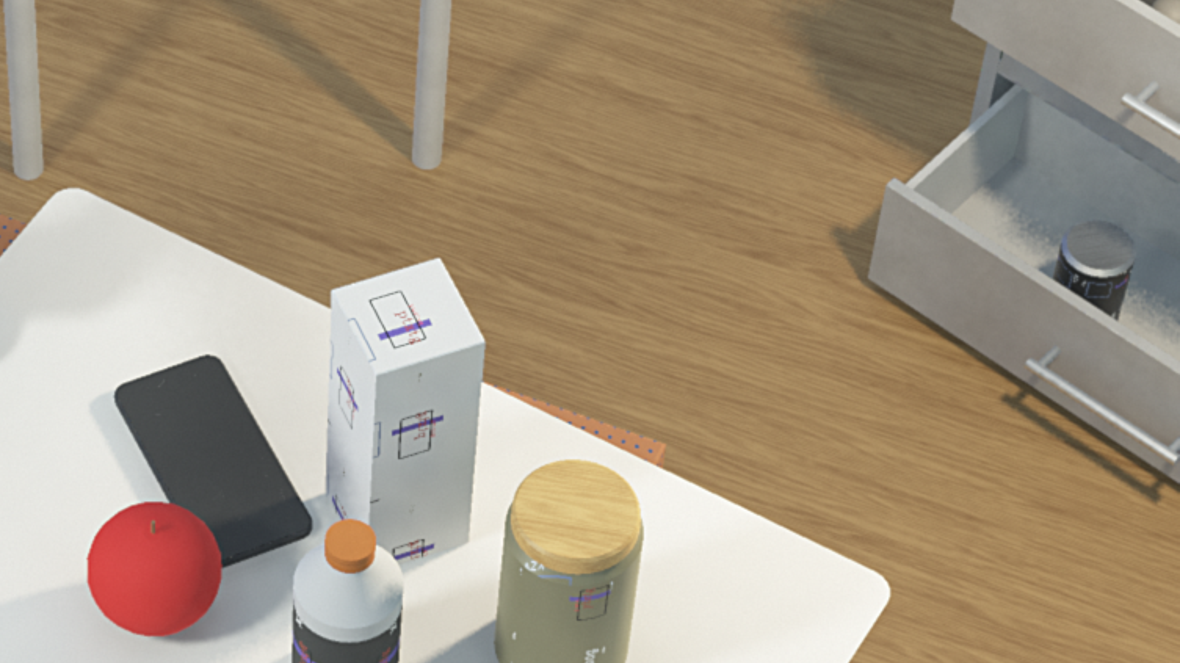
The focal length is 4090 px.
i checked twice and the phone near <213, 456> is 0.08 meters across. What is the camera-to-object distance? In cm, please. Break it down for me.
Real span ≈ 8.0 cm (as stated)
Endpoints: (161, 490), (262, 432)
Span in the image = √((262 - 161)² + (490 - 432)²) = 116 px
Distance from the camera = focal length × real span / span in the image = 4090 × 8.0 / 116 = 282.1 cm
